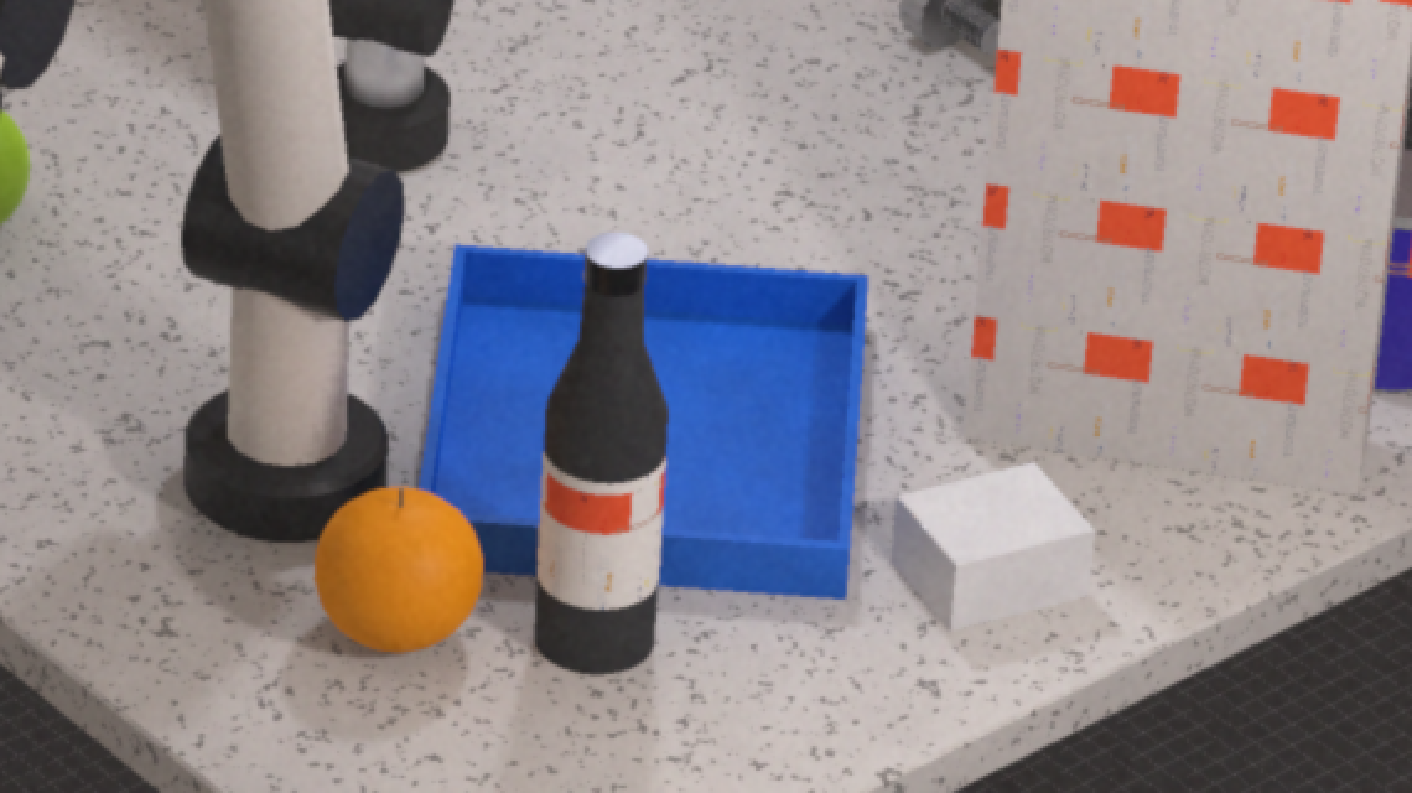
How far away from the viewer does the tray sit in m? 4.14
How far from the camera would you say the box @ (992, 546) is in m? 3.97
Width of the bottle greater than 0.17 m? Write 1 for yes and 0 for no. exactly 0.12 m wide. 0
